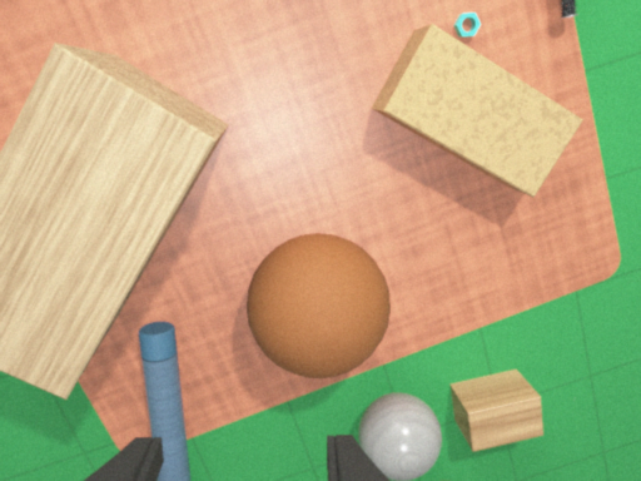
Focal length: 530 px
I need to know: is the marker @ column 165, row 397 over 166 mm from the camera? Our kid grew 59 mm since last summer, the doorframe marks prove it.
Yes.
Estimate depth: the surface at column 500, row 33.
Roughly 244 mm from the viewpoint.
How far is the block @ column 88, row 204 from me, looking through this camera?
Somewhere near 176 mm.
